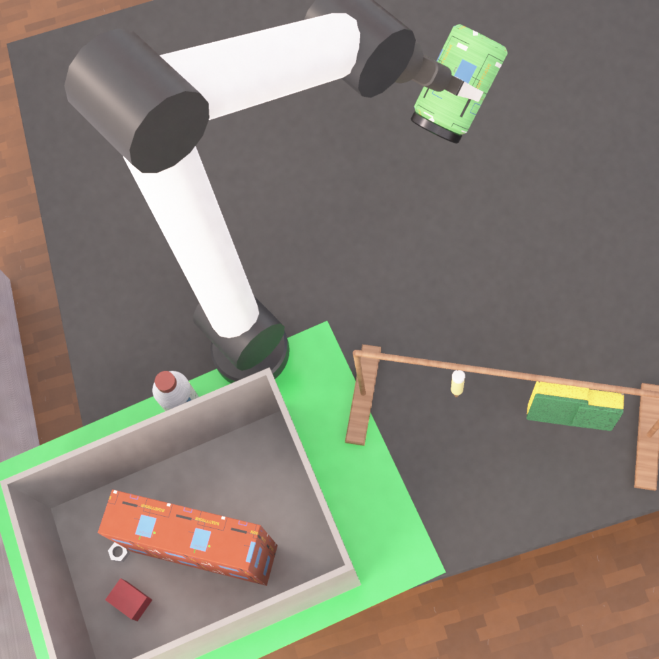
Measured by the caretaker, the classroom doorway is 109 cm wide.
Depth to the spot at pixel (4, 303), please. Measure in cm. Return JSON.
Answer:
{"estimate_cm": 248.7}
